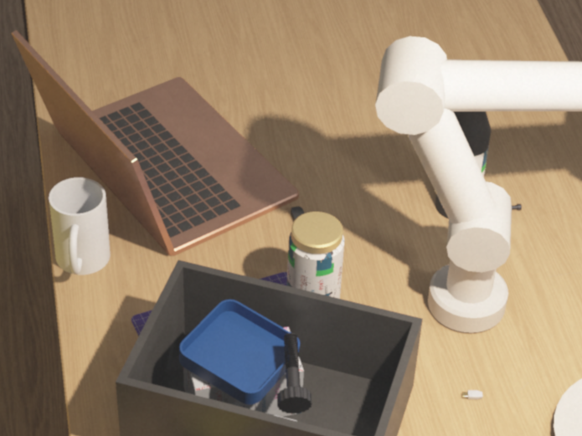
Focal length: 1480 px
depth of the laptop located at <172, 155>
about 2.06m
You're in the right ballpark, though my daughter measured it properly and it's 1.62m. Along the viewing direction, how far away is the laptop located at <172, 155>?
1.62m
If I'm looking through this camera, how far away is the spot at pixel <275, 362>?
about 1.33m
